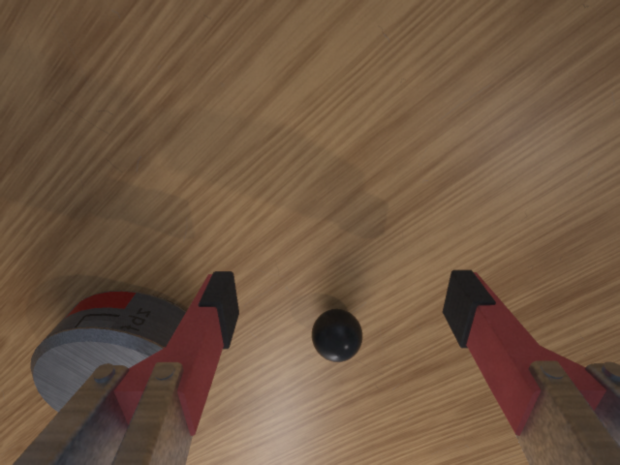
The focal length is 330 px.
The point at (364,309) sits 18.4 cm from the camera.
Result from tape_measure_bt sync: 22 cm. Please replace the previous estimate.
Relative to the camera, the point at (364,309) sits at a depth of 22 cm.
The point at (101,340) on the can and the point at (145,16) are 16.1 cm apart.
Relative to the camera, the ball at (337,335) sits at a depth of 19.4 cm.
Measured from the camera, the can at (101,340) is 17.9 cm away.
